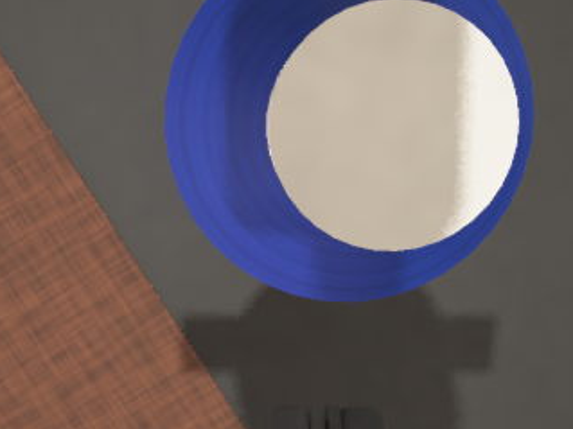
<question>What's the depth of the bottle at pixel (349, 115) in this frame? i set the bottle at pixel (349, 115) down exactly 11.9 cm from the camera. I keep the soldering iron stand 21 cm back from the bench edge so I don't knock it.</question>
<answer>11.9 cm</answer>
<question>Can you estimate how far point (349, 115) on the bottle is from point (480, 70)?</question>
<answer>2.1 cm</answer>
